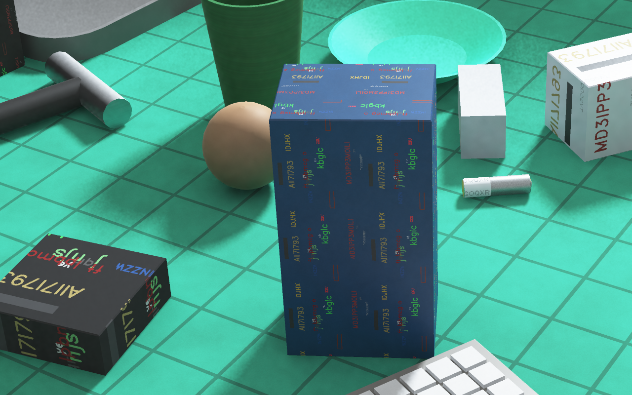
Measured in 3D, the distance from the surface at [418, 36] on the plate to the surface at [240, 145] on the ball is 30 centimeters.
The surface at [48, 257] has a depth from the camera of 100 centimeters.
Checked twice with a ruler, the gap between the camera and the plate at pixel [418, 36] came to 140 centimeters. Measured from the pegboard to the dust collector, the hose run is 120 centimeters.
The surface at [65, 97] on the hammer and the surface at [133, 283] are 32 centimeters apart.
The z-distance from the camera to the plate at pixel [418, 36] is 140 centimeters.
